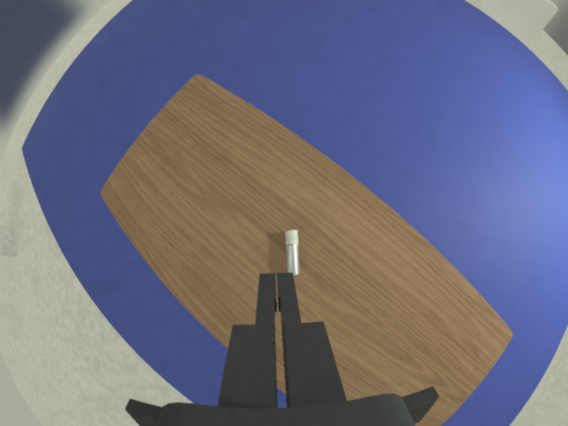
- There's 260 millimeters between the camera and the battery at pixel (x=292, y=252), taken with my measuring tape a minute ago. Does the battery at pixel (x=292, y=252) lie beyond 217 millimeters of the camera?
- yep
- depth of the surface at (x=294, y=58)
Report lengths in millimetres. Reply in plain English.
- Along the camera's viewing axis, the surface at (x=294, y=58) is 320 millimeters out.
